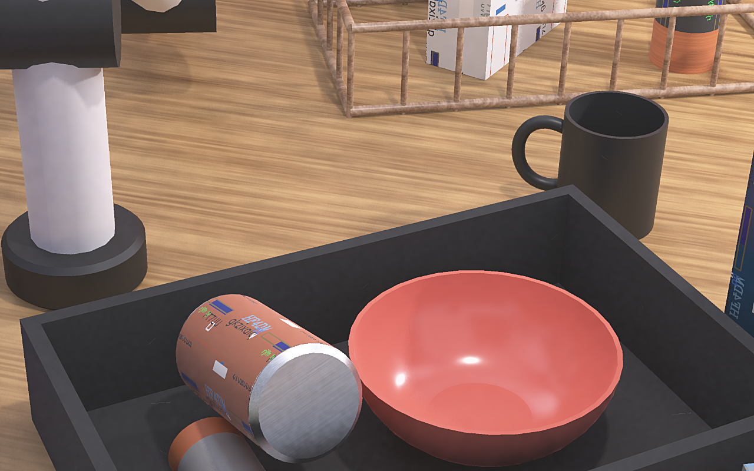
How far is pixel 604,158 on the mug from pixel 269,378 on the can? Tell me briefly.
About 377 mm apart.
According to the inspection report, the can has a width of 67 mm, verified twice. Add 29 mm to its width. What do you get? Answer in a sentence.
Going by the figure you gave, it's 96 mm.
